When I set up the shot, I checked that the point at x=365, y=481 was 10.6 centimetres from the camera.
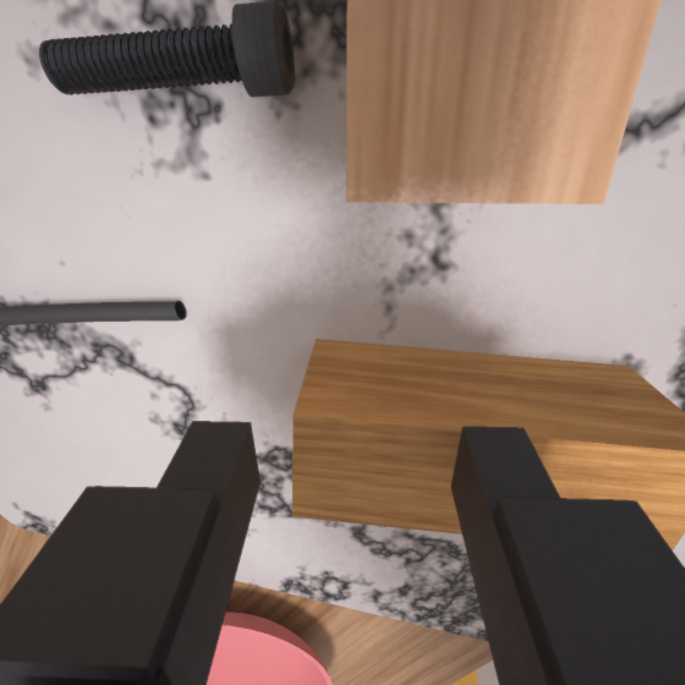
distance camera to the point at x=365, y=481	10.6 centimetres.
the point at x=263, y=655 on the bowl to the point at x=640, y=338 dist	25.1 centimetres.
